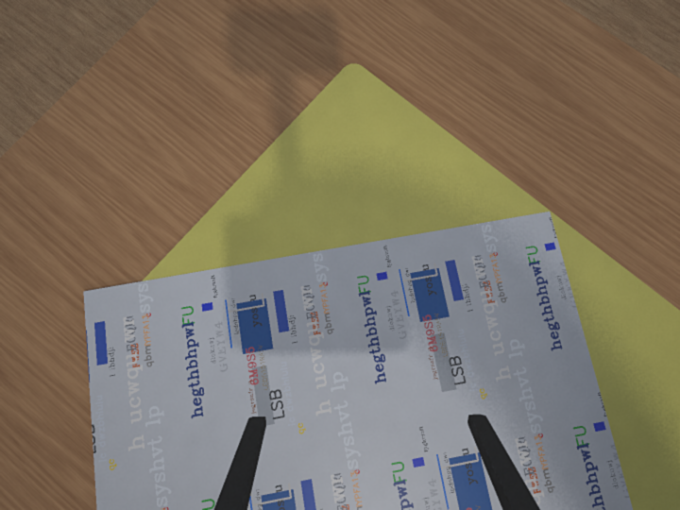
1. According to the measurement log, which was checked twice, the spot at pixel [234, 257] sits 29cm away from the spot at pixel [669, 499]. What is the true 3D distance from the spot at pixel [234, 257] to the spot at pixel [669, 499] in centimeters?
29cm
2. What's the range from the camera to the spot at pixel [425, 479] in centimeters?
~19.5cm
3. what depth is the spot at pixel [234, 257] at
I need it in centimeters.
~21.4cm
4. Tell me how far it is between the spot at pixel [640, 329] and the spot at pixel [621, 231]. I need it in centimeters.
~6.2cm
